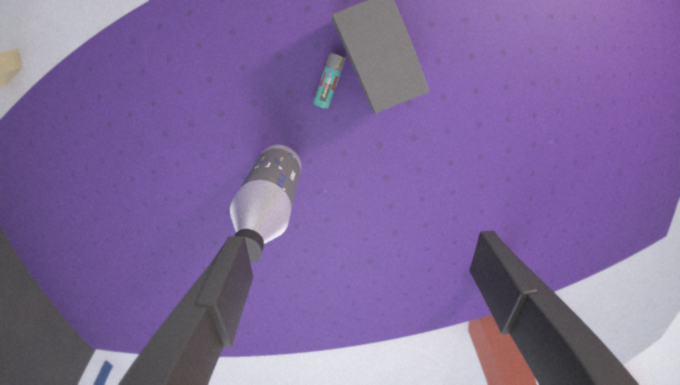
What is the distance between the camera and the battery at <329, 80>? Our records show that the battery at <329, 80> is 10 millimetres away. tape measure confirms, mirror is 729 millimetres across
It looks closer to 362 millimetres, so I'd double-check that 10 millimetres.
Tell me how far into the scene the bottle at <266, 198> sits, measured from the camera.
296 millimetres.
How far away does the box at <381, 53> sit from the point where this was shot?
292 millimetres.
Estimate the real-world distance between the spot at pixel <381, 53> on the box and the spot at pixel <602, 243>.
693 millimetres.
